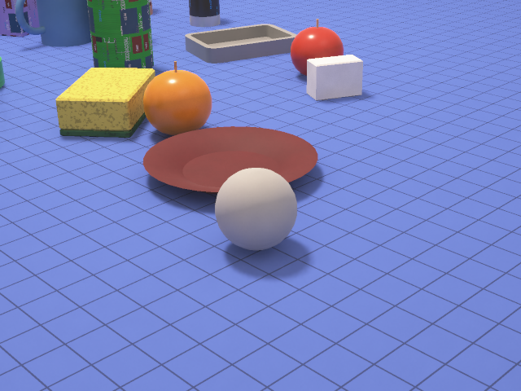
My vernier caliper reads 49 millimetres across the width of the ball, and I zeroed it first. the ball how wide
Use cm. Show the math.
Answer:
Physical size ≈ 4.9 cm (given)
So the width is 4.9 cm.
